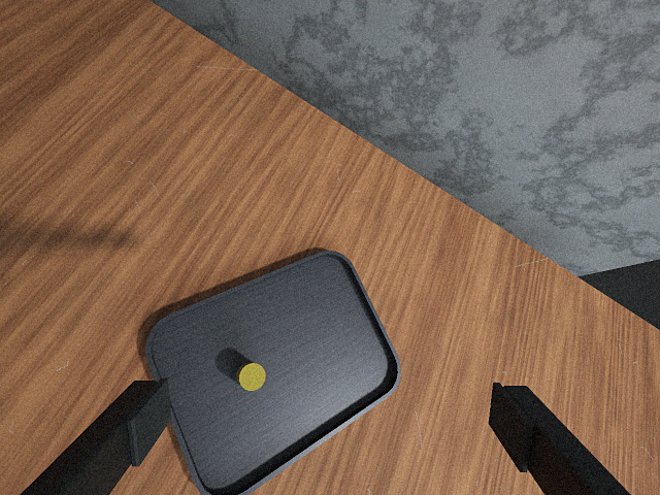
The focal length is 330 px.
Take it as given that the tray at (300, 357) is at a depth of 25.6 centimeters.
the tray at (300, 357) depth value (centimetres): 25.6
